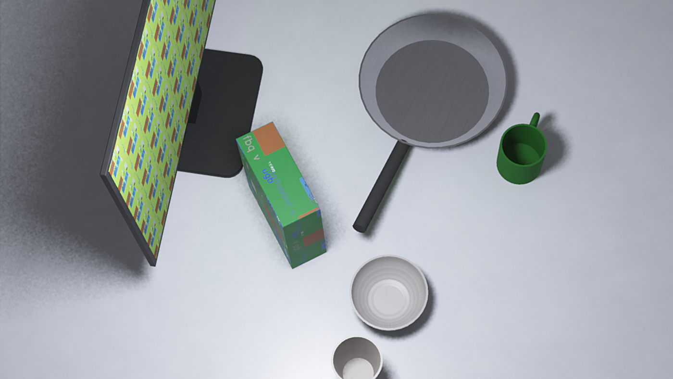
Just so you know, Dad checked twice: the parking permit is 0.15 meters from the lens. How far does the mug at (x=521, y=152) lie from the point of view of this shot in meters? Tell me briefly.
The mug at (x=521, y=152) sits about 2.15 meters away.

